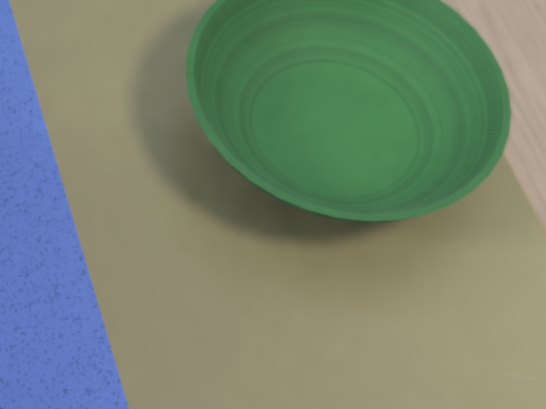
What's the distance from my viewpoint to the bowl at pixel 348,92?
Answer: Approximately 460mm
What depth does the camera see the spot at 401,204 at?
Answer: Approximately 420mm
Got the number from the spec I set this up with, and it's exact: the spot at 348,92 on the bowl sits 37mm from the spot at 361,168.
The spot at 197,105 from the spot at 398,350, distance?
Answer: Approximately 111mm
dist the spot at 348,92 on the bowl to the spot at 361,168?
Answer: 37mm
